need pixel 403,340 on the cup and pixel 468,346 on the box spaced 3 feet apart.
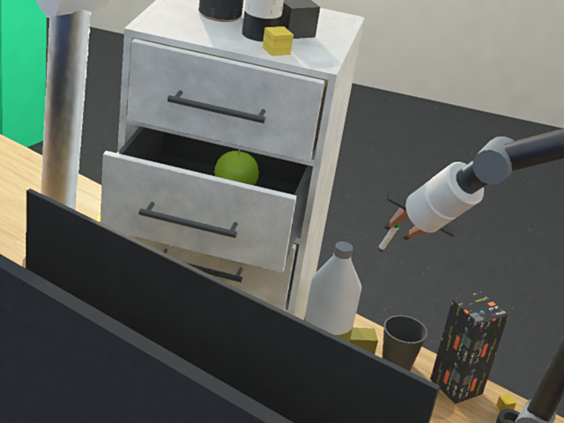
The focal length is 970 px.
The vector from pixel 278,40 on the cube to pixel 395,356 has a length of 2.2 feet.
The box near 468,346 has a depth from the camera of 5.8 feet.
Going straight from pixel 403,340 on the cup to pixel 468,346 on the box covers 0.6 feet.
